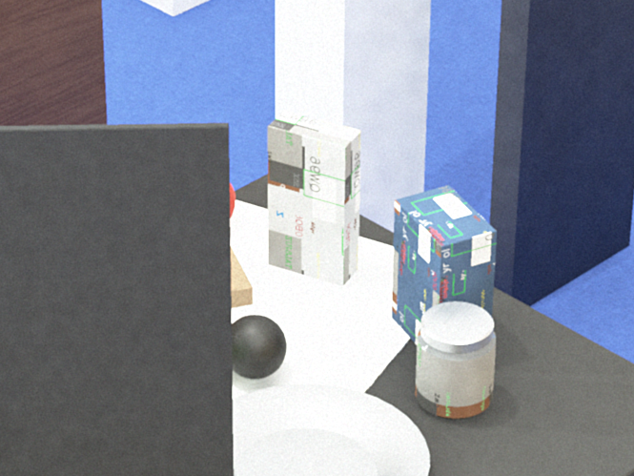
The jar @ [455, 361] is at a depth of 2.51 meters.
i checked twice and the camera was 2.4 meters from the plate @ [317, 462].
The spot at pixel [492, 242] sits 2.48 meters from the camera.
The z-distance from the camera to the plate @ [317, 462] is 2.4 meters.
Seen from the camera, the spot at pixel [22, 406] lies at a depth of 2.15 meters.
